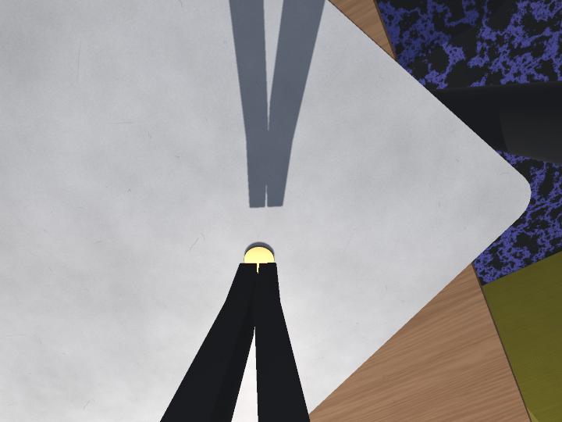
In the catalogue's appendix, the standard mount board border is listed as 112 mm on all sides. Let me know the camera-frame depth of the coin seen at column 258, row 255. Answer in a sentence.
Measured from the camera, the coin seen at column 258, row 255 is 172 mm away.
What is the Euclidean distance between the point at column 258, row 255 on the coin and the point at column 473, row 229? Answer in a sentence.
A straight line from the point at column 258, row 255 on the coin to the point at column 473, row 229 would be 130 mm long.
